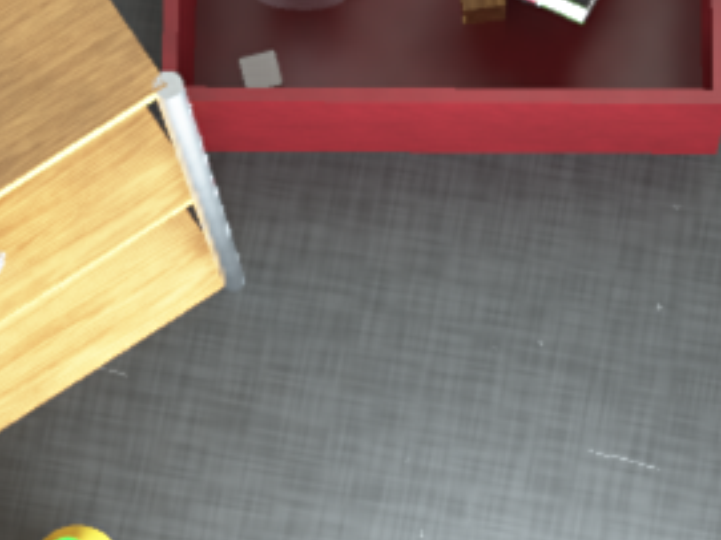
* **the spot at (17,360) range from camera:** 2.2 m
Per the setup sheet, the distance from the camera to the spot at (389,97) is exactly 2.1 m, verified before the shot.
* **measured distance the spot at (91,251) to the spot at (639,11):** 0.5 m
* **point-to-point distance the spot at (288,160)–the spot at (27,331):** 0.2 m
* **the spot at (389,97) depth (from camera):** 2.1 m
